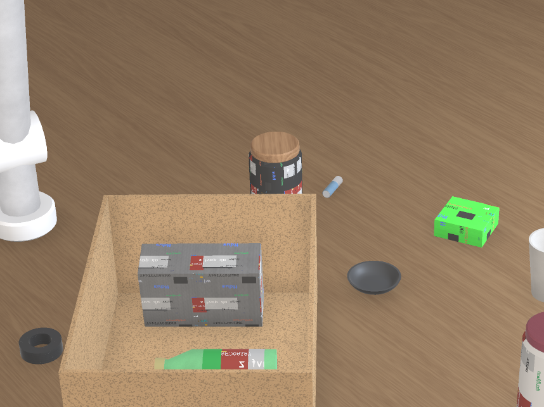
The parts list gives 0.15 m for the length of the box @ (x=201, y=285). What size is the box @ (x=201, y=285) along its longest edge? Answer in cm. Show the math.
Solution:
True size ≈ 15.0 cm (as stated)
Answer: 15.0 cm
